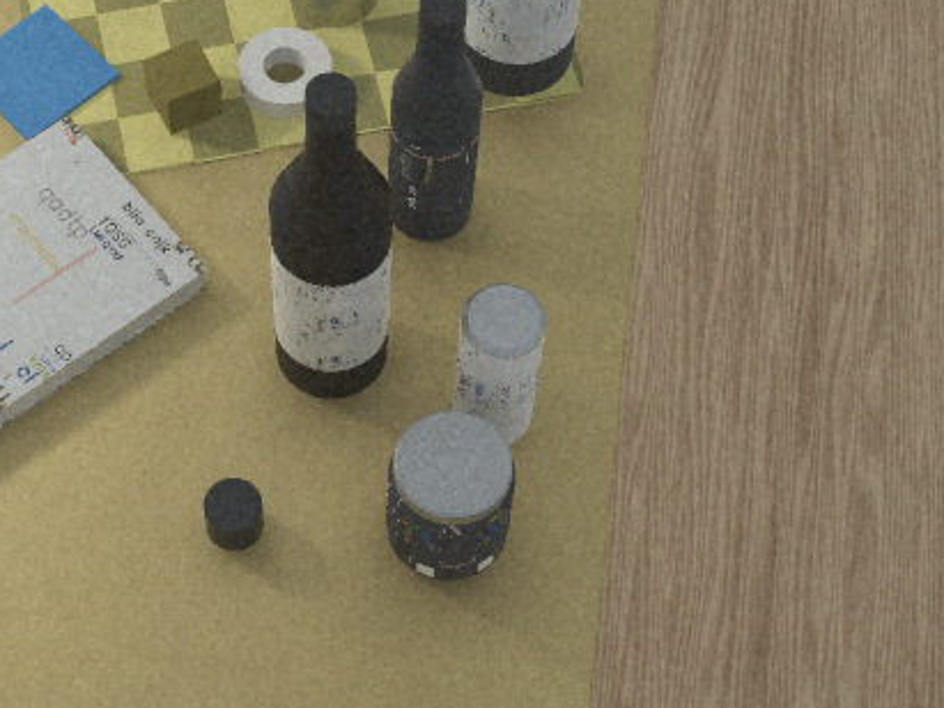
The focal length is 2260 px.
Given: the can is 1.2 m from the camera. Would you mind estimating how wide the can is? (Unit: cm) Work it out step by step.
Depth = 120.0 cm (as stated)
Edges: (457, 355), (539, 369)
Apparent size = √((539 − 457)² + (369 − 355)²) = 83 px
Actual size = depth × apparent size ÷ focal length = 120.0 × 83 ÷ 2260 = 4.4 cm
